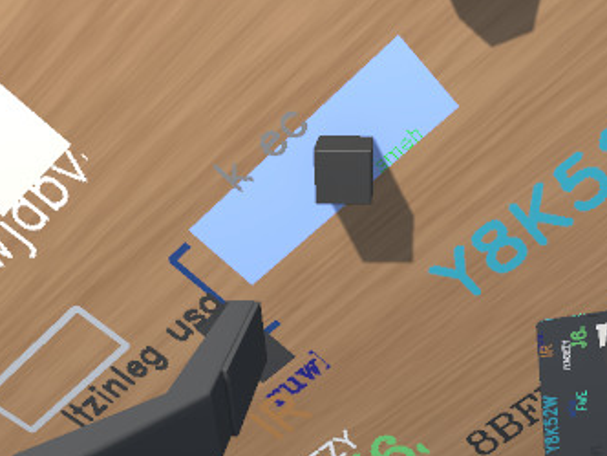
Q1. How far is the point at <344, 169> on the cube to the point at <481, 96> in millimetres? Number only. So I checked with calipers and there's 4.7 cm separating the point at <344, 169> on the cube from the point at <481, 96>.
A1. 47

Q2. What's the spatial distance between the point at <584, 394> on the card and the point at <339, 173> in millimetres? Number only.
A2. 129

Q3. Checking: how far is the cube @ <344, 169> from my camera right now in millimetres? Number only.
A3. 167

